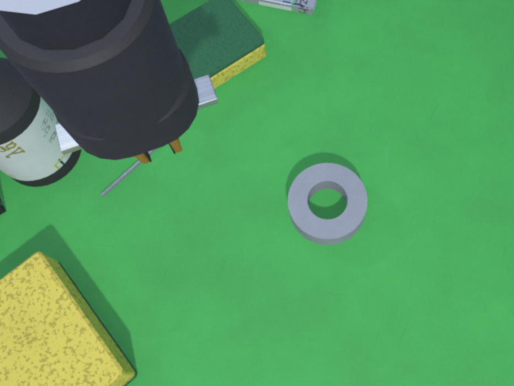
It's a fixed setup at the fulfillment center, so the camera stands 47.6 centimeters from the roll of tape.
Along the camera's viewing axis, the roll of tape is 47.6 centimeters out.
